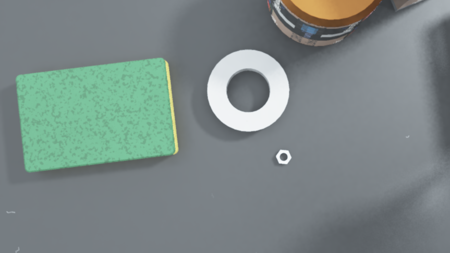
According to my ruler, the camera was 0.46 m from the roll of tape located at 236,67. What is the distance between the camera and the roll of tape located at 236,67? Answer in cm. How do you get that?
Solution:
Distance ≈ 46.0 cm (given)
There's nothing to calculate: the depth is 46.0 cm.
